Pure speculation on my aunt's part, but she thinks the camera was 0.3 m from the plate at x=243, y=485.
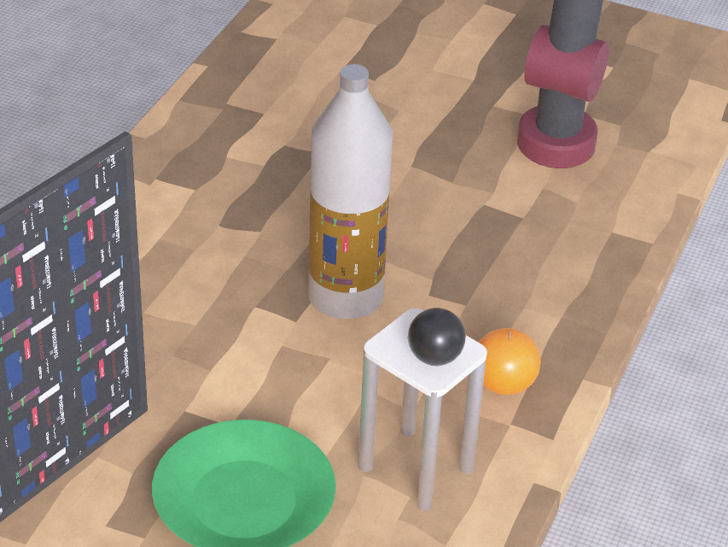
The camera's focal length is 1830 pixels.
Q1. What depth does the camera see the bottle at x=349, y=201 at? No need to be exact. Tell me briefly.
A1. The bottle at x=349, y=201 sits 2 m from the camera.

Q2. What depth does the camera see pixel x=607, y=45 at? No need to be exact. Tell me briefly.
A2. Pixel x=607, y=45 sits 2.3 m from the camera.

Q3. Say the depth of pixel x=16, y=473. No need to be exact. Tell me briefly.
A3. Along the camera's viewing axis, pixel x=16, y=473 is 1.7 m out.

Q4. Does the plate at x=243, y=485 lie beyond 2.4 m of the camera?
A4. No.

